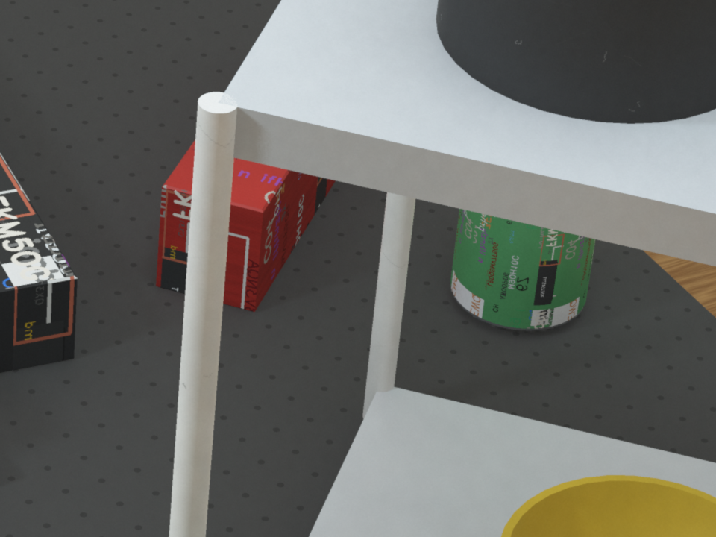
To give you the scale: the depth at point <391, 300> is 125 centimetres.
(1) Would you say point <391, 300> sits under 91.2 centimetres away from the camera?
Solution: no
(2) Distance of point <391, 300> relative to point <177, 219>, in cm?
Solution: Straight line: 12.2 centimetres.
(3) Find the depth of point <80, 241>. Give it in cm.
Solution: It's 137.4 centimetres away.
